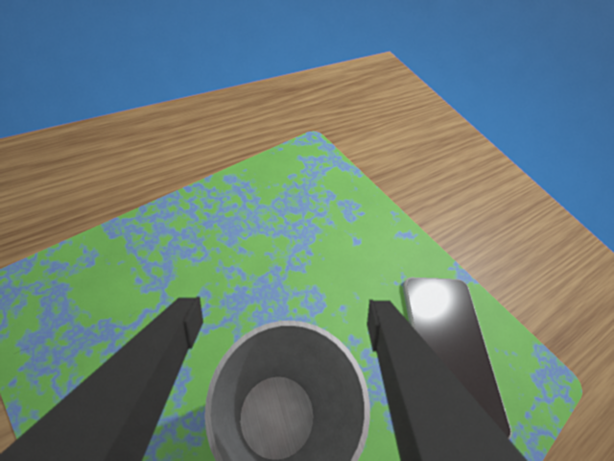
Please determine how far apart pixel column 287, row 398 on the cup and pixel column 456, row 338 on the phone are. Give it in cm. 16.8
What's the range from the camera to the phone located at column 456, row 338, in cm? 32.3
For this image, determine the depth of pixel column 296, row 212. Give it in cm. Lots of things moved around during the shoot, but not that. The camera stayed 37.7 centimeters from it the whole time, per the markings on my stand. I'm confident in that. 37.7
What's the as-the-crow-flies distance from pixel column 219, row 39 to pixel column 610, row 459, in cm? 179.7
